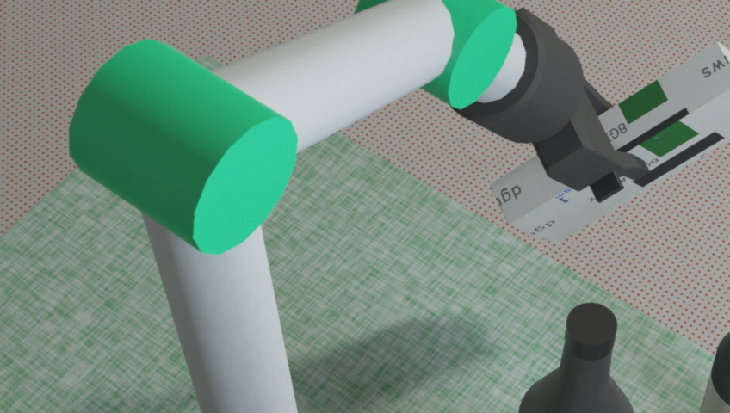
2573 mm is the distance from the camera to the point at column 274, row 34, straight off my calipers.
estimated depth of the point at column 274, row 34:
2573 mm
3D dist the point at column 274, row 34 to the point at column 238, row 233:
1904 mm
